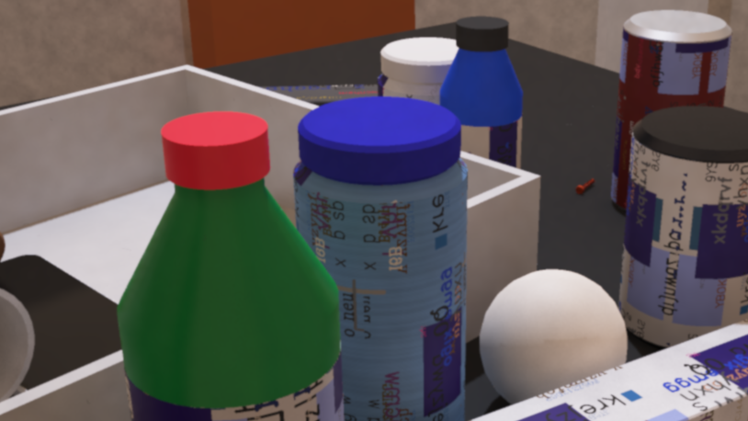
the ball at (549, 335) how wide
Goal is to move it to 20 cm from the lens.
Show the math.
Depth ≈ 49.8 cm
Opposite edges: (480, 354), (615, 305)
Size in the image = √((615 - 480)² + (354 - 305)²) = 144 px
Focal length ≈ 1140 px
Real size = depth · size in the image / focal length = 49.8 · 144 / 1140 = 6.3 cm
